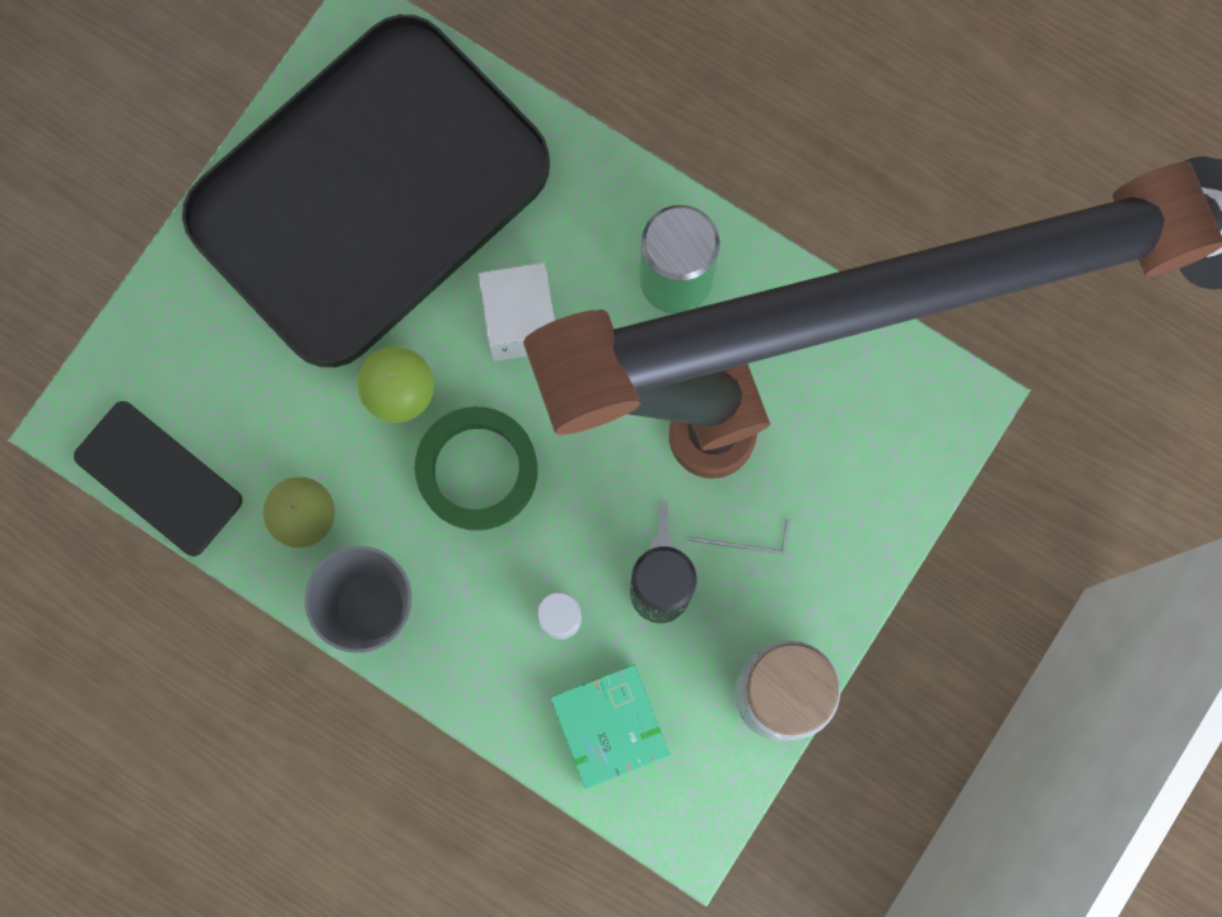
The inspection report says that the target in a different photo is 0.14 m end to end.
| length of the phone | 0.15 m |
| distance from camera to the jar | 1.47 m |
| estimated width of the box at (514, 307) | 0.06 m |
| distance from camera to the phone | 1.61 m |
